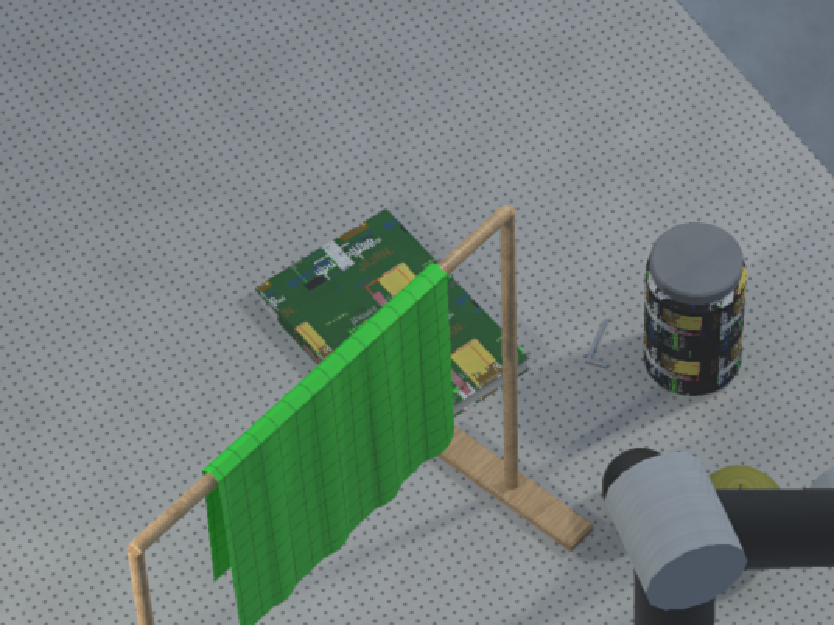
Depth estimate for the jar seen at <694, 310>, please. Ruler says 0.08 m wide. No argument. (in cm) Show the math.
Physical size: about 8.0 cm (from the question)
Edges: (645, 306), (743, 312)
Size in pixels = sqrt((743 - 645)^2 + (312 - 306)^2) = 98 px
Focal length: about 4280 px
Distance = focal length * physical size / size in pixels = 4280 * 8.0 / 98 = 349.4 cm
